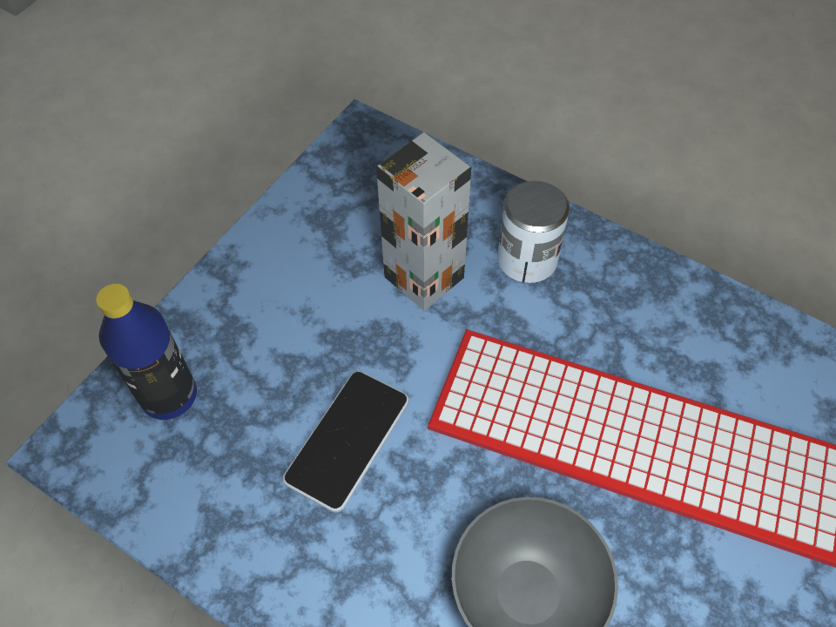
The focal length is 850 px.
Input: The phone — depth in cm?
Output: 92.3 centimetres.
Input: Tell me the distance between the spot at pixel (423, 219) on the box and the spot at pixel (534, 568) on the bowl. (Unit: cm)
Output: 36.8 centimetres.
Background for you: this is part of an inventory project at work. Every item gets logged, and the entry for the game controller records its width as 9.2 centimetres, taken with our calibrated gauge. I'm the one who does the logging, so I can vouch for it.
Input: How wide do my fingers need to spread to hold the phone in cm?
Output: 7.5 centimetres.
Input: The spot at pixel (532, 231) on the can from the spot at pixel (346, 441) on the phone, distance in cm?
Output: 30.8 centimetres.
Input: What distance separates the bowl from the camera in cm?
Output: 85.3 centimetres.
